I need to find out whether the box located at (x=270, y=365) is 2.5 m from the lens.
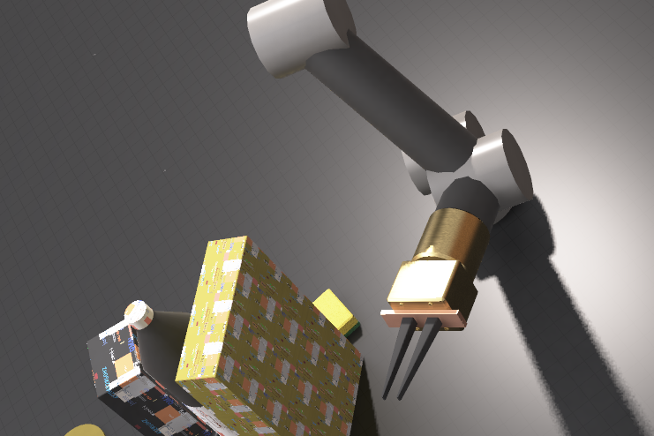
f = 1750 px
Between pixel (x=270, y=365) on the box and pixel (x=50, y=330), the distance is 0.62 m.
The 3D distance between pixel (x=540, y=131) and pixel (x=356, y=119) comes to 0.3 m.
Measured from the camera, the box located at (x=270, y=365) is 2.03 m away.
